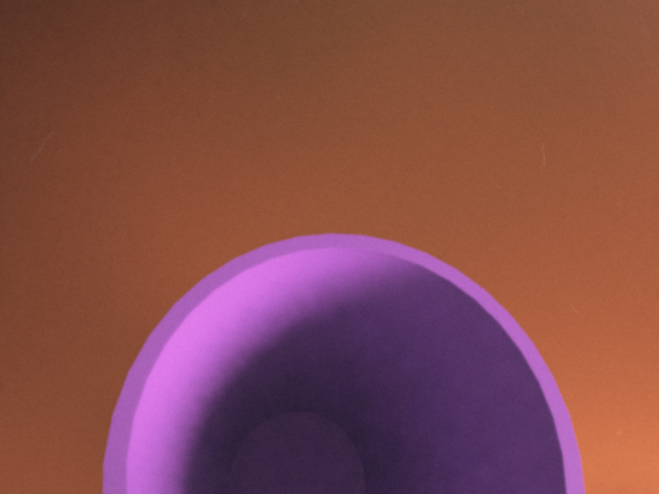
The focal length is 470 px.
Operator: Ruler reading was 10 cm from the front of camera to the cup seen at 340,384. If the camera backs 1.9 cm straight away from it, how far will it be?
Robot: 11.9 cm
